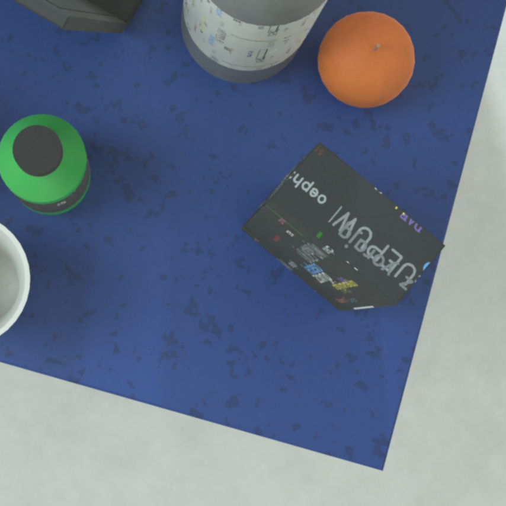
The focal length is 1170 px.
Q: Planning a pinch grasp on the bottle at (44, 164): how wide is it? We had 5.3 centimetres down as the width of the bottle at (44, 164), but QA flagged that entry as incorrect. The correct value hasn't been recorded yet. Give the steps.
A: Depth ≈ 74.0 cm
Endpoints: (9, 188), (82, 140)
Size in the image = √((82 - 9)² + (188 - 140)²) = 87 px
Physical size = depth · size in the image / focal length = 74.0 · 87 / 1170 = 5.5 cm
